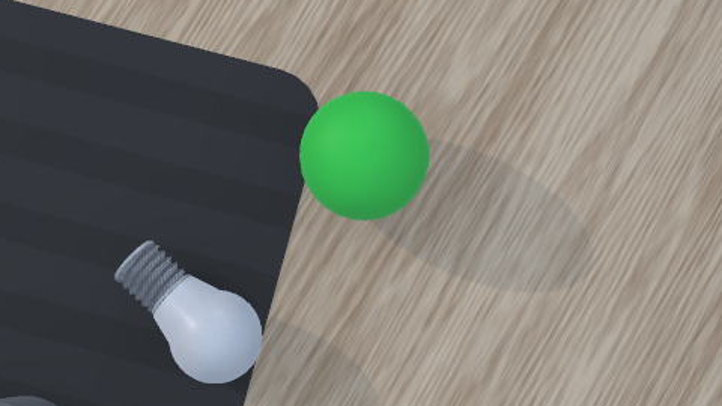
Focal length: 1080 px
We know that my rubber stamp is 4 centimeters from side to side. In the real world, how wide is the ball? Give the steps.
Depth ≈ 32.2 cm
Edges: (318, 201), (408, 110)
Apparent span = √((408 - 318)² + (201 - 110)²) = 128 px
Real span = depth × apparent span / focal length = 32.2 × 128 / 1080 = 3.8 cm
